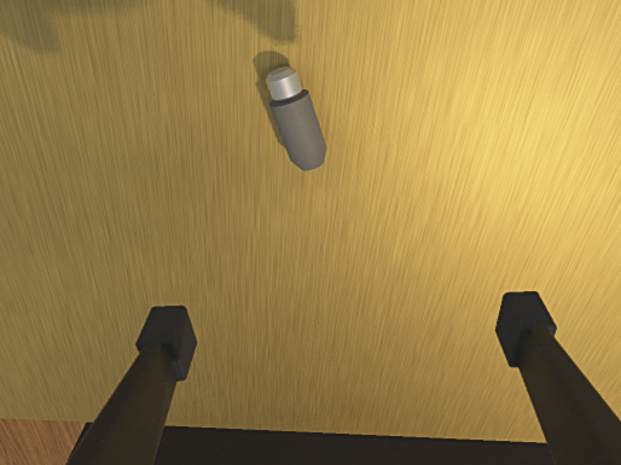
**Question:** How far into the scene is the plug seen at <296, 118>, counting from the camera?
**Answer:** approximately 22.5 cm

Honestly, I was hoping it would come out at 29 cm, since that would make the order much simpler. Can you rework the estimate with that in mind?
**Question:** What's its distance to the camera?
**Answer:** approximately 22.5 cm

